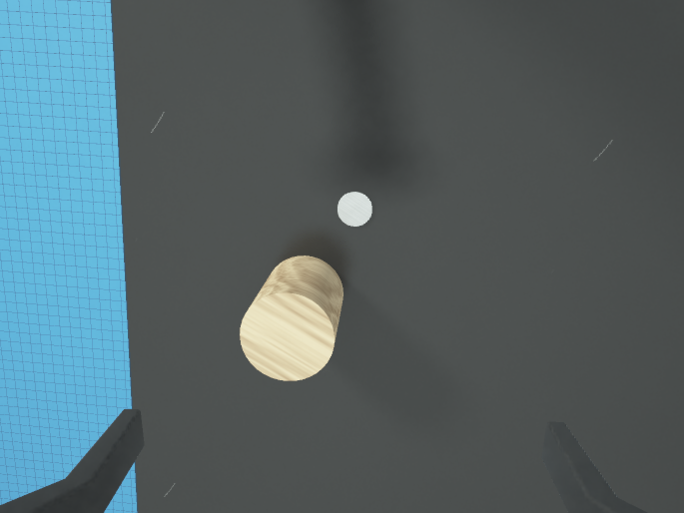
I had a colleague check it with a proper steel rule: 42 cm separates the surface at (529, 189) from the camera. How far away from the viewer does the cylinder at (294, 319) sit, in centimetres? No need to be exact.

36 cm

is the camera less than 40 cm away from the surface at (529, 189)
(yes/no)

no

